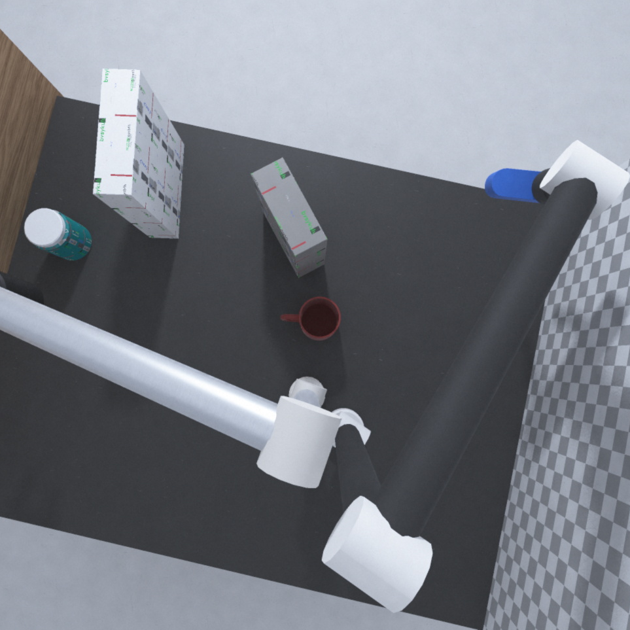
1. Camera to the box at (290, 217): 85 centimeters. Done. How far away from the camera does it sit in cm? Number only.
85
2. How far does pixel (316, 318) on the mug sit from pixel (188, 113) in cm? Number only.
104
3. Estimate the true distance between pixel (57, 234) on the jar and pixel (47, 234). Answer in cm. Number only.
1.9
